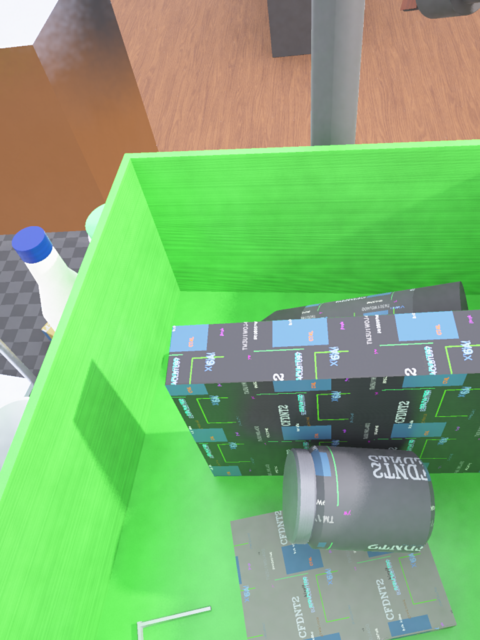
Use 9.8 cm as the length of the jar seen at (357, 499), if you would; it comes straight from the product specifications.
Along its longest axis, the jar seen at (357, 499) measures 9.8 cm.
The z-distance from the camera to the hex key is 37.1 cm.
